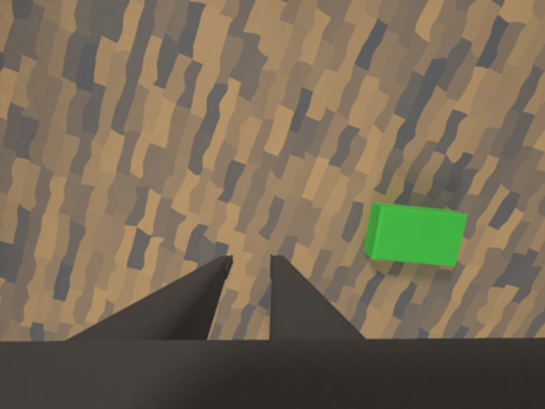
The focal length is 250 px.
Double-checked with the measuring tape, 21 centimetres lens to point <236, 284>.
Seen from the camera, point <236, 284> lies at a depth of 21 centimetres.
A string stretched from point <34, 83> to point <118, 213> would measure 11 centimetres.
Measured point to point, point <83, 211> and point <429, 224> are 26 centimetres apart.
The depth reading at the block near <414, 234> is 18 centimetres.
